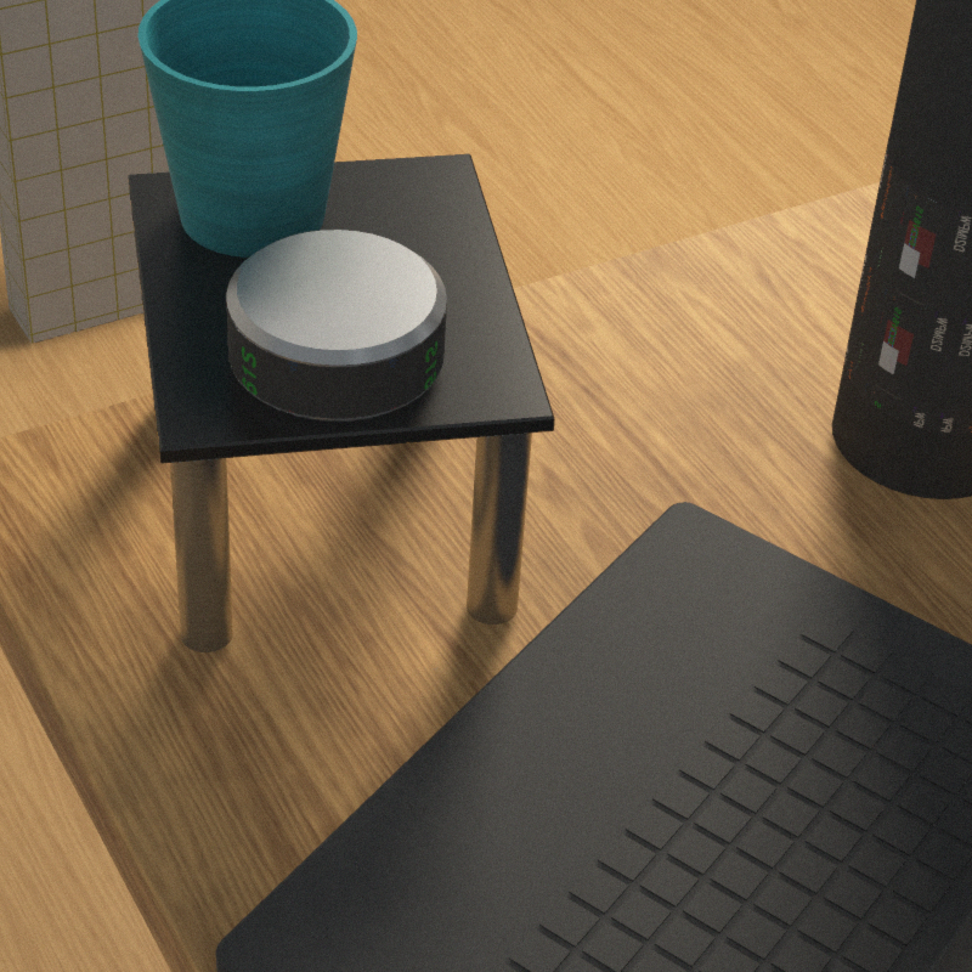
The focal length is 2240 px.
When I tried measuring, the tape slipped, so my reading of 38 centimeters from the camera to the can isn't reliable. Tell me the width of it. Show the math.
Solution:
Depth ≈ 85.1 cm
Edges: (227, 325), (445, 325)
Apparent size = 445 - 227 = 218 px
Actual size = depth · apparent size / focal length = 85.1 · 218 / 2240 = 8.3 cm
